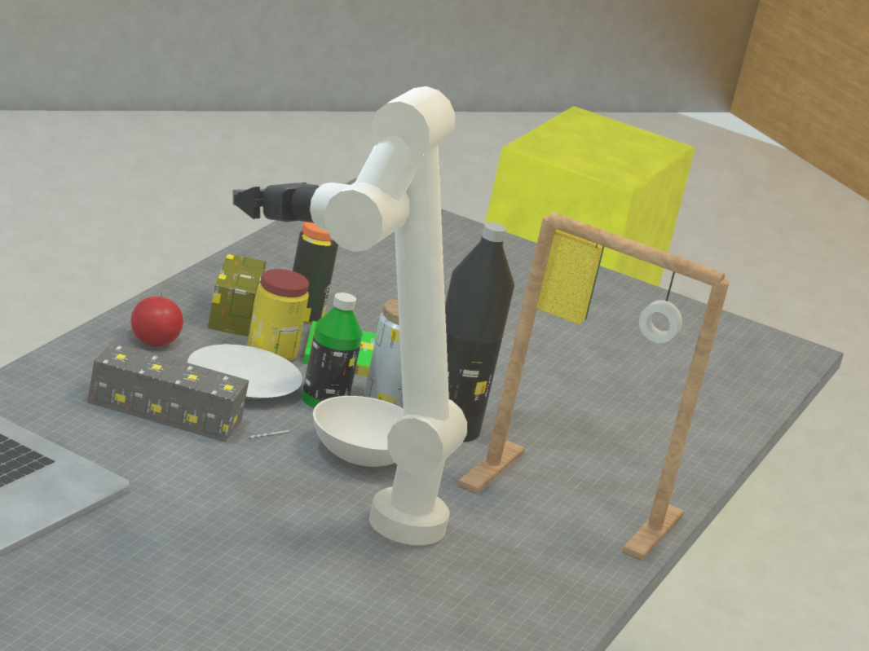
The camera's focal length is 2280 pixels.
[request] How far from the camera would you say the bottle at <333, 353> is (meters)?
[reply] approx. 3.16 m
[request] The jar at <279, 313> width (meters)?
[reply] approx. 0.07 m
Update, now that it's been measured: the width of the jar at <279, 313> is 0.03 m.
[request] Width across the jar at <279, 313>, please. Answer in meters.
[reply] 0.03 m
